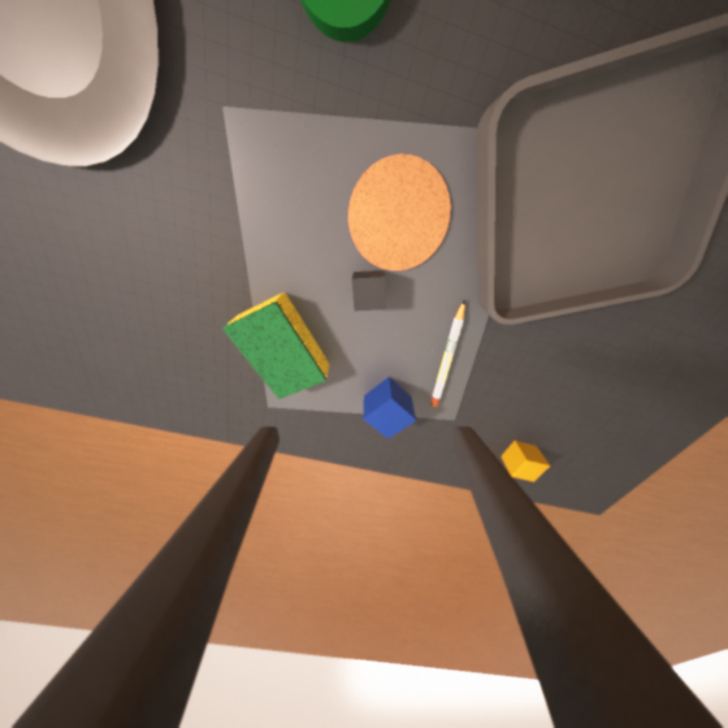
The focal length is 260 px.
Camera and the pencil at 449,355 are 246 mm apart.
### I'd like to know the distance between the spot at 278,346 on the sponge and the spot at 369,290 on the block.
Straight-line distance, the spot at 278,346 on the sponge to the spot at 369,290 on the block: 89 mm.

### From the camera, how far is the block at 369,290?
Relative to the camera, the block at 369,290 sits at a depth of 200 mm.

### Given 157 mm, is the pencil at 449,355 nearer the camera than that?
no

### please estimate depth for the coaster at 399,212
The distance from the camera to the coaster at 399,212 is 192 mm.

